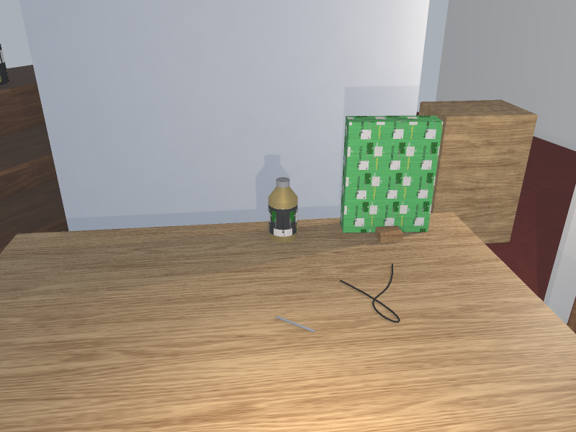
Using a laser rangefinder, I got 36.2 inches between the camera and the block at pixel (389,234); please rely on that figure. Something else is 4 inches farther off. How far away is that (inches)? 40.2
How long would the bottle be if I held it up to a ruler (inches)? 4.9
